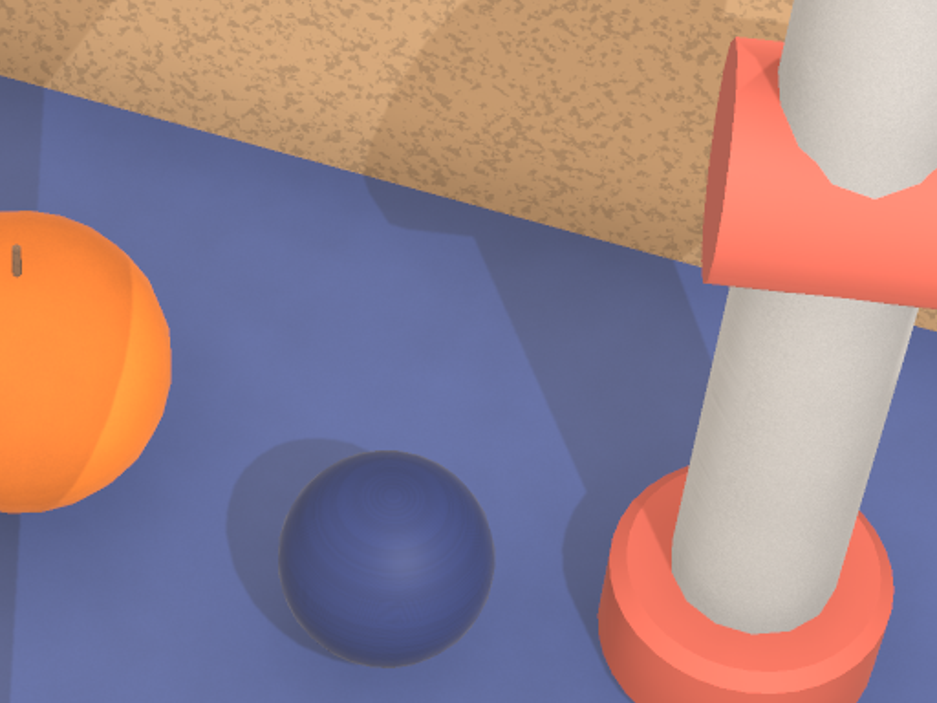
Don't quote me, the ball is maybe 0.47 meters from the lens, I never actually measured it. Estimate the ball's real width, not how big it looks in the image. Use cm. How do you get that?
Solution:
Depth ≈ 89.2 cm
Edge pixels: (279, 559), (493, 559)
Size in pixels = 493 - 279 = 214 px
Focal length ≈ 3470 px
Physical size = depth · size in pixels / focal length = 89.2 · 214 / 3470 = 5.5 cm
